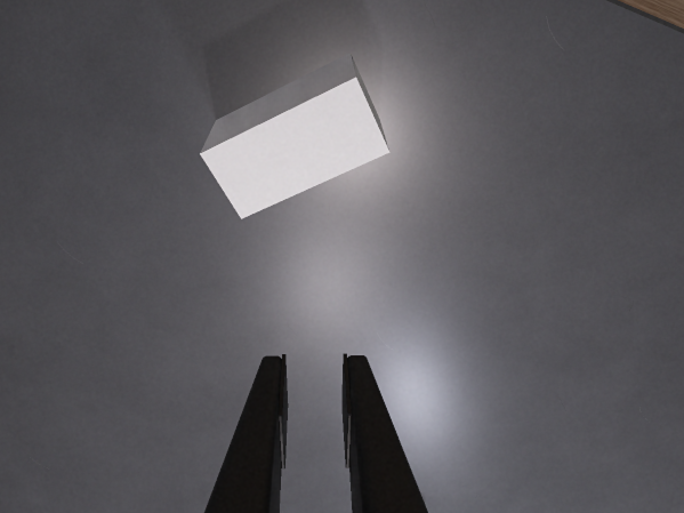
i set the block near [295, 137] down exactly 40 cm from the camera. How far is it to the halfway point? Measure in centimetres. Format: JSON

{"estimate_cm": 20}

